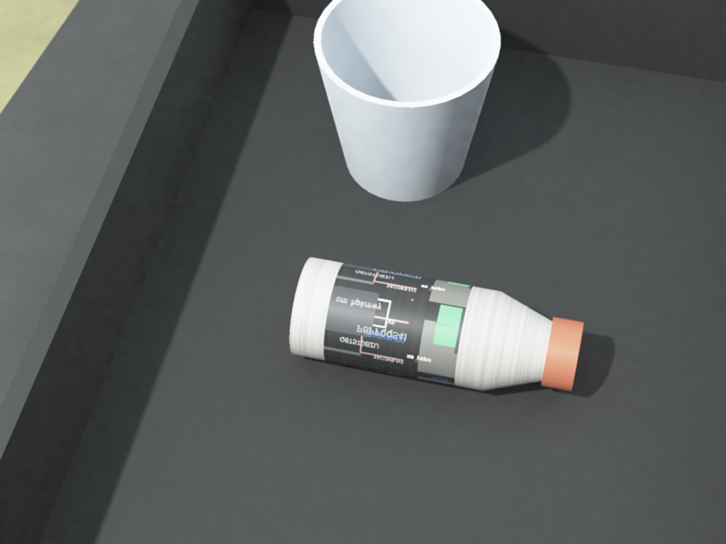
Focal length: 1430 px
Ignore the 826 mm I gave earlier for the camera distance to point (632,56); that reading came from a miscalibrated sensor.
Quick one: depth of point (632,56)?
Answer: 735 mm
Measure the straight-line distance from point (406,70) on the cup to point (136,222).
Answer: 159 mm
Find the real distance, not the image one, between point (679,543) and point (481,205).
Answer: 192 mm
